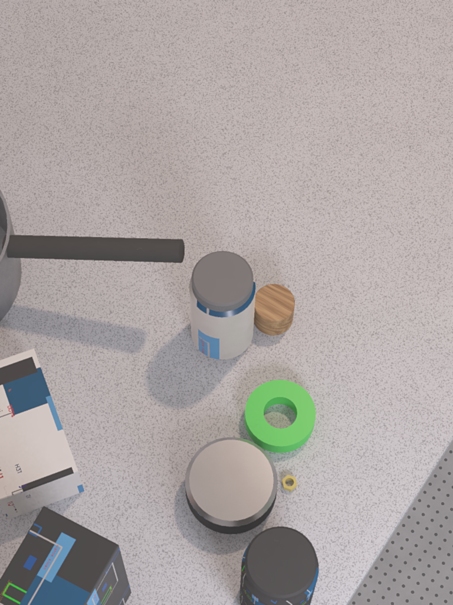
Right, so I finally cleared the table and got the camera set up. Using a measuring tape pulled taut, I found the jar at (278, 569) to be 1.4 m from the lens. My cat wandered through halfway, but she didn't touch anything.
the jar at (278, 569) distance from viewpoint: 1.4 m
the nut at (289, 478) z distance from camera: 1.62 m
